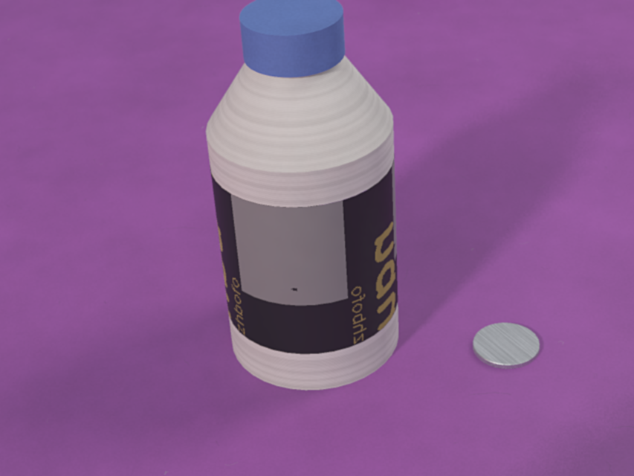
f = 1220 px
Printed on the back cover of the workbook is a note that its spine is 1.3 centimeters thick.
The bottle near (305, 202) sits 35.5 centimeters from the camera.
